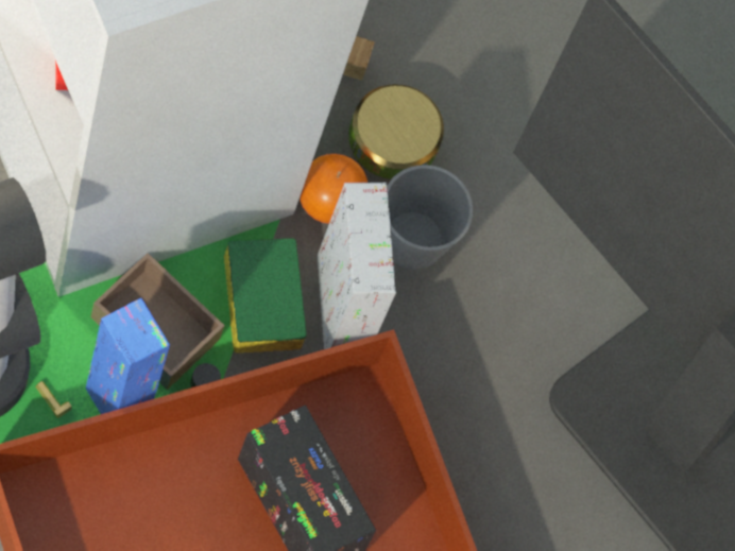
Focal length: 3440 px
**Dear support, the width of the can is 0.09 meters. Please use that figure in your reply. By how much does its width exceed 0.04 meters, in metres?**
0.05 meters.

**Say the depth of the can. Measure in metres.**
3.2 meters.

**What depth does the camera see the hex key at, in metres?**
3.09 meters.

